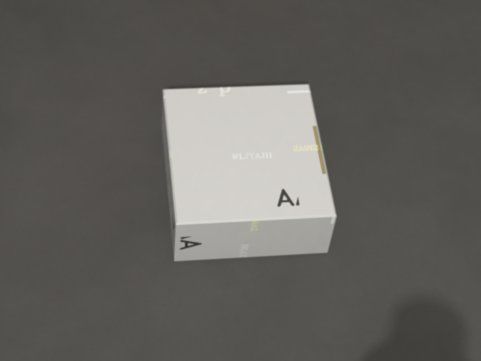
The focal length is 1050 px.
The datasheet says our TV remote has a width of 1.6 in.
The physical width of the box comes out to 2.8 in.
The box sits 18.2 in from the camera.
